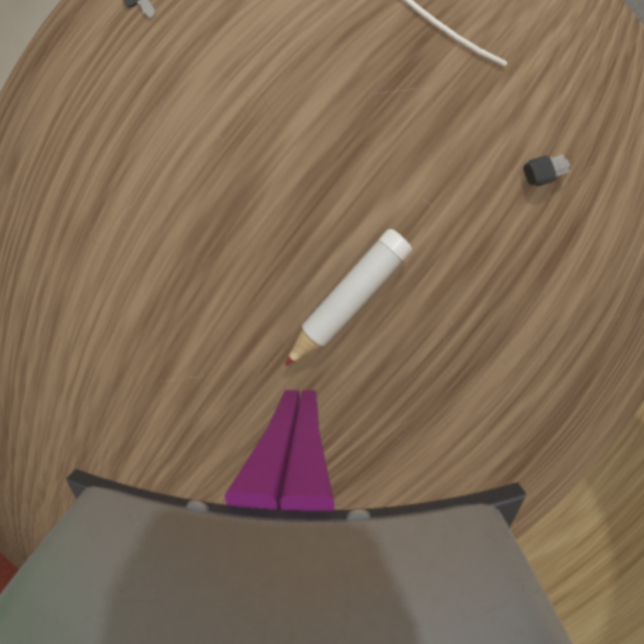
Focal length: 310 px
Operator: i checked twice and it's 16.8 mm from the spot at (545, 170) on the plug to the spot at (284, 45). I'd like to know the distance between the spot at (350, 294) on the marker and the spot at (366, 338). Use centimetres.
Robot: 3.3 cm
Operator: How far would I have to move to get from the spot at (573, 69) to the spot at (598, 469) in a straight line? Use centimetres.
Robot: 45.2 cm
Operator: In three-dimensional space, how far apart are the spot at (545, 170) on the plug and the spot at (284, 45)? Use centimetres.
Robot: Roughly 16.8 cm. The 16.8 mm figure must have the wrong number or unit.
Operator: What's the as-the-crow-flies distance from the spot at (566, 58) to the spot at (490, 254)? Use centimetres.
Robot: 17.6 cm
